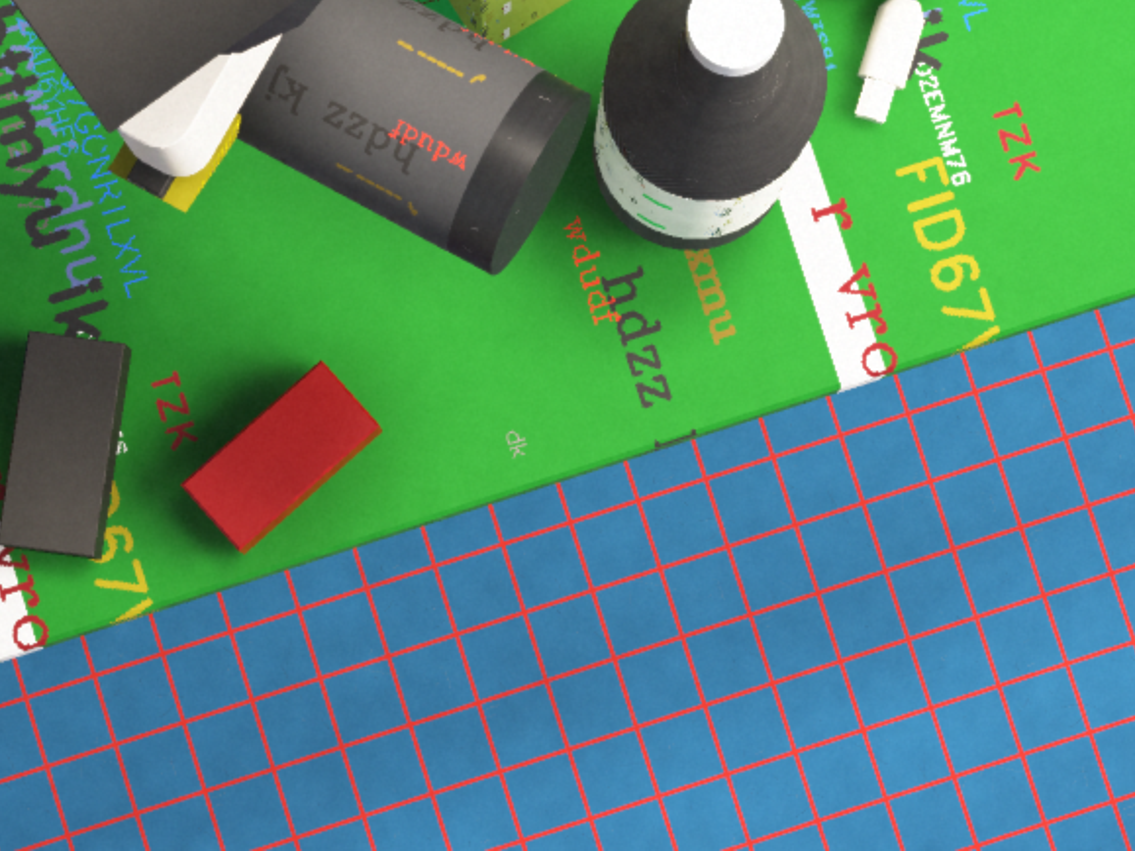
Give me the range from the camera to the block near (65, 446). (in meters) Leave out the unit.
1.51

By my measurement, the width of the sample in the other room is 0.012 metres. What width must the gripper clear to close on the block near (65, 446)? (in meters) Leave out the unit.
0.04

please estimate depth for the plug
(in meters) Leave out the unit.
1.54

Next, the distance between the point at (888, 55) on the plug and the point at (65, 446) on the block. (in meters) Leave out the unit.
0.35

